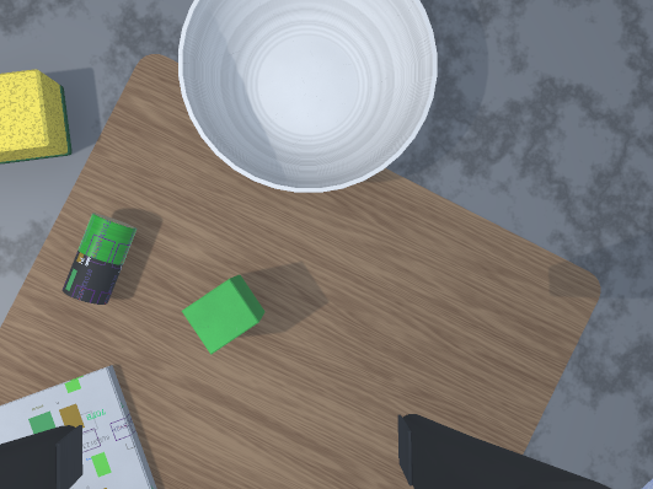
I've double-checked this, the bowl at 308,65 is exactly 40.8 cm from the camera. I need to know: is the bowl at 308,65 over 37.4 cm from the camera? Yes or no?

yes

